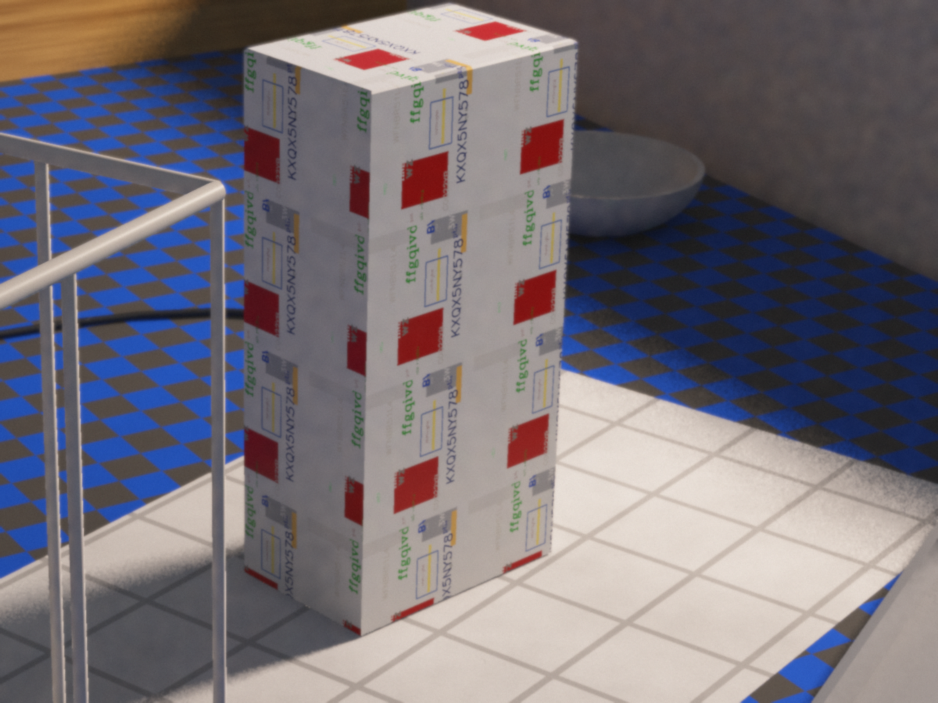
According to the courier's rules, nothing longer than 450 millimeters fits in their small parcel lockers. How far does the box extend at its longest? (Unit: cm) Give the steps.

Depth ~ 81.4 cm
Opposite edges: (410, 12), (410, 614)
Size in pixels = 614 - 12 = 602 px
Focal length ~ 2520 px
Actual size = depth * size in pixels / focal length = 81.4 * 602 / 2520 = 19.4 cm
